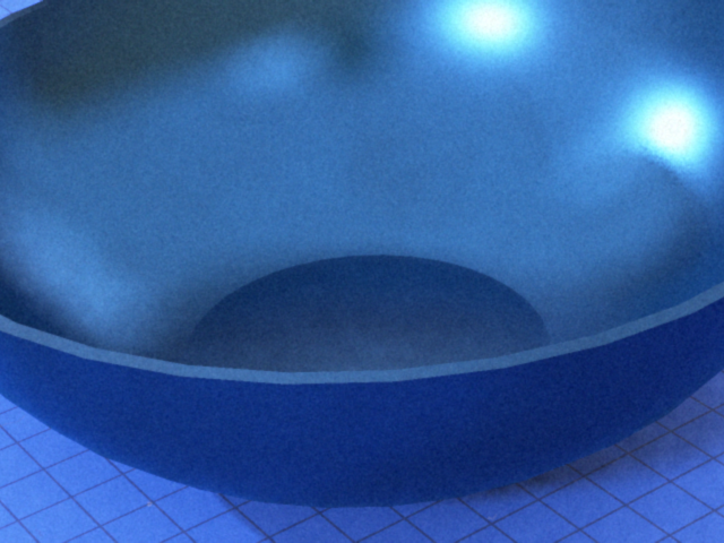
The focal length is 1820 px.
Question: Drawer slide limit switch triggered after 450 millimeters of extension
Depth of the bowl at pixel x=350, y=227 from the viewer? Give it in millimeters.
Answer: 411 millimeters

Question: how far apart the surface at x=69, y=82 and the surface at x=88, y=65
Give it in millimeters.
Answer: 7 millimeters

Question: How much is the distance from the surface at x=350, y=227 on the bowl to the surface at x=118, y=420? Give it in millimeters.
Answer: 137 millimeters

